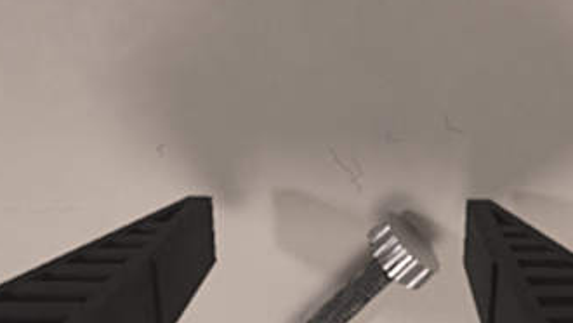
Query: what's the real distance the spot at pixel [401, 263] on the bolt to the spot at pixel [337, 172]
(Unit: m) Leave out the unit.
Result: 0.03
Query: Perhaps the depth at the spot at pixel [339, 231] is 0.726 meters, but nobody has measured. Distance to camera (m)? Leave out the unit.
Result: 0.145
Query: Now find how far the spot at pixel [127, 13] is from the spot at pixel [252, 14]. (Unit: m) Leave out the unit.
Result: 0.031
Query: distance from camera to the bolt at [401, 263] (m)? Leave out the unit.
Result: 0.123
